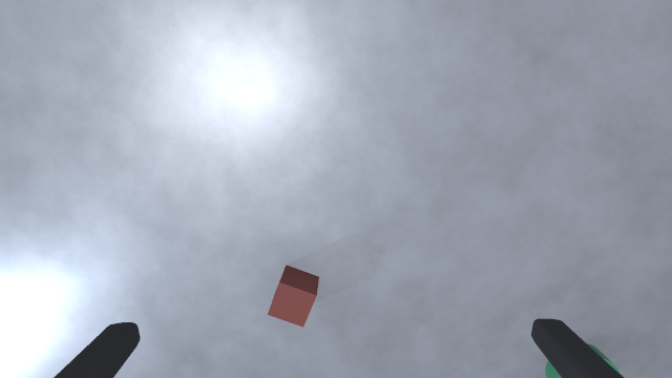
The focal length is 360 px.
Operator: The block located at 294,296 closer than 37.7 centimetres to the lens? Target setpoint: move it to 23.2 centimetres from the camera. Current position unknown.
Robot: yes
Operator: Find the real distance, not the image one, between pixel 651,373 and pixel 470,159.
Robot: ~27.1 centimetres
